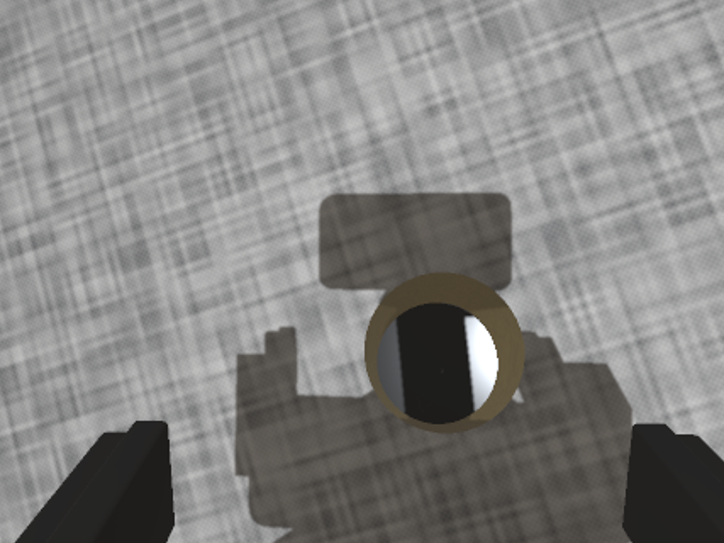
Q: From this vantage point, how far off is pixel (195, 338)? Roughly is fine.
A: 30 cm
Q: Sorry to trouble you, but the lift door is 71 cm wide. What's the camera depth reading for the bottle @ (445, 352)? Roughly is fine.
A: 16 cm
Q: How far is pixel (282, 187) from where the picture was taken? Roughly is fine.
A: 29 cm
